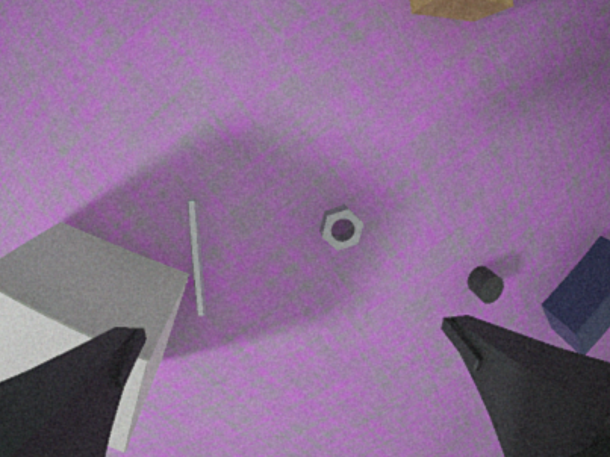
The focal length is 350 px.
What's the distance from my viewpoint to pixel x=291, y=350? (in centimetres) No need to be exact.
21 cm

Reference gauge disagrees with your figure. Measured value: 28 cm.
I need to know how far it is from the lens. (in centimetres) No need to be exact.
28 cm

